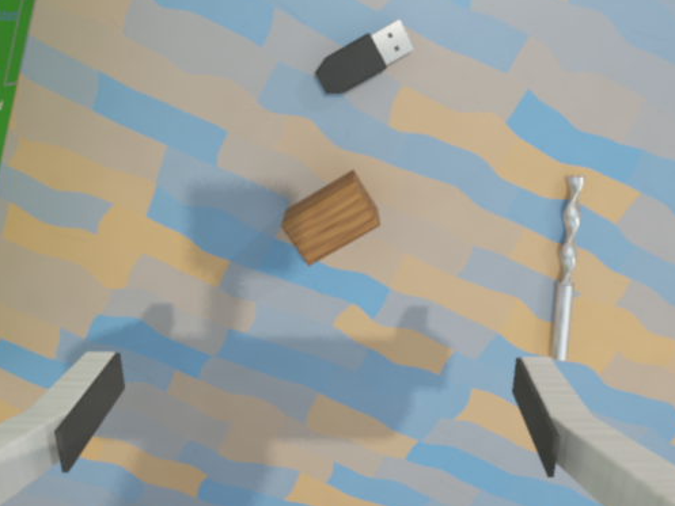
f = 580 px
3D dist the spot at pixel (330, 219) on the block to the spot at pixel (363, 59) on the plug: 0.061 m
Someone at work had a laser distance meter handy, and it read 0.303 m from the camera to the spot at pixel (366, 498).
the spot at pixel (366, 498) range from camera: 0.303 m
